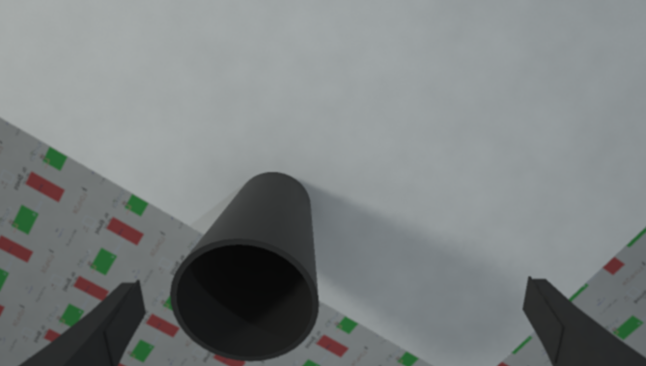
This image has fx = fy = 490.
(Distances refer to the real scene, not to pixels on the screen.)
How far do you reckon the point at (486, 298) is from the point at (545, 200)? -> About 8.5 centimetres, straight-line.
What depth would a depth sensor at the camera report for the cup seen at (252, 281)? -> Maybe 29.4 centimetres.
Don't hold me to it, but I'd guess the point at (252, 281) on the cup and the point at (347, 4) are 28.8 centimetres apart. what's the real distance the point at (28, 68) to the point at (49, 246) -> 98 centimetres or so.
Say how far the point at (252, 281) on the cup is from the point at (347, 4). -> It's about 17.2 centimetres.
